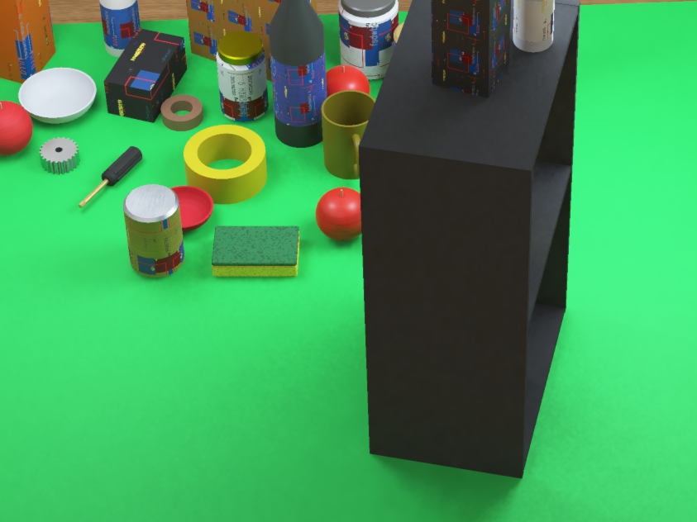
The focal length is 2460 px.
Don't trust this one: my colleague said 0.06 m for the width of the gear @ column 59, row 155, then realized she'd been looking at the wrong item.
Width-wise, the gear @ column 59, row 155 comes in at 0.05 m.
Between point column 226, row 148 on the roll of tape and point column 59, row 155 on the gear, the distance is 0.23 m.
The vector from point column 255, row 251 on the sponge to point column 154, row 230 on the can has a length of 0.15 m.
